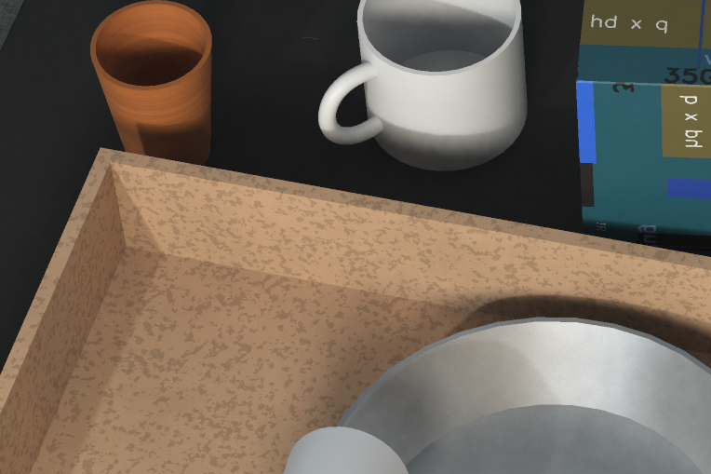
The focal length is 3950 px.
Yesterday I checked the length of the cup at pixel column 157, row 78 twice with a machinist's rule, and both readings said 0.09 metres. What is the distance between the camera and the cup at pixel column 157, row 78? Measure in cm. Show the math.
Real size ~ 9.0 cm, as given
Endpoints: (149, 156), (151, 0)
Apparent size = sqrt((151 - 149)**2 + (156 - 0)**2) = 156 px
Depth = focal length * real size / apparent size = 3950 * 9.0 / 156 = 227.9 cm
